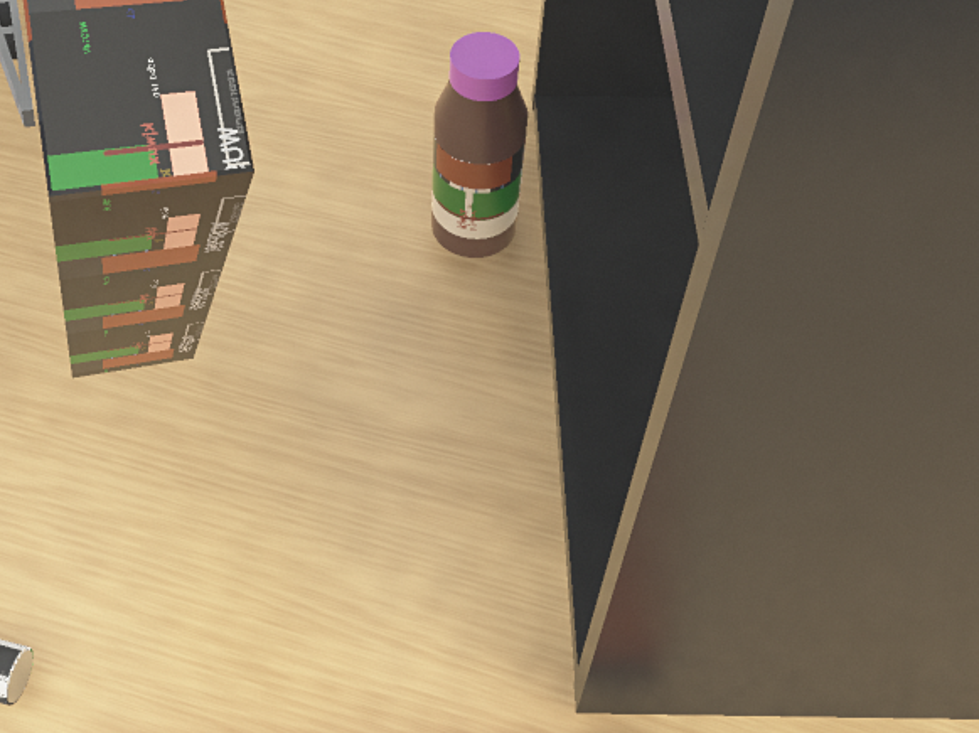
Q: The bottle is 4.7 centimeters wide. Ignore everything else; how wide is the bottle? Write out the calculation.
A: Physical size ≈ 4.7 cm (as stated)
Answer: 4.7 cm
